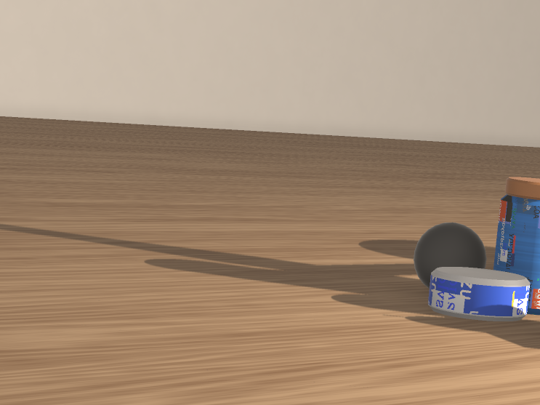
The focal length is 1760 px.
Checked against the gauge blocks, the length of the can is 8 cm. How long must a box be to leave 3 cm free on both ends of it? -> 14 cm
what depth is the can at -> 142 cm
